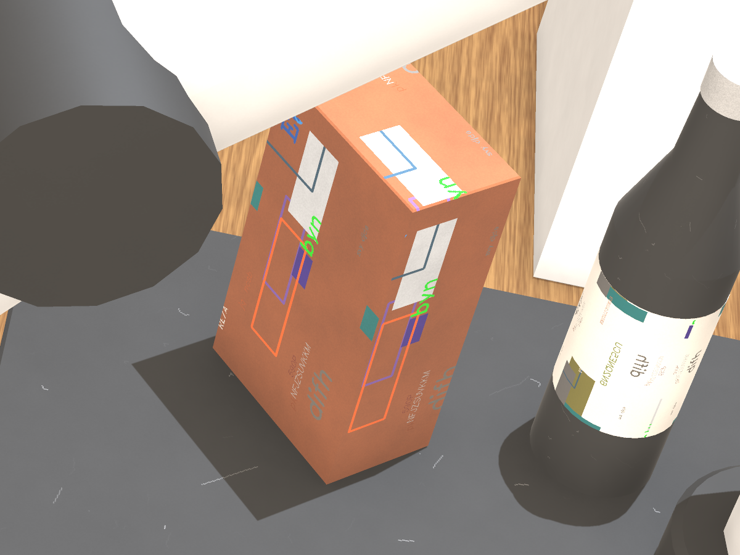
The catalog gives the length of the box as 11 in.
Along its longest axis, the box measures 11 in.
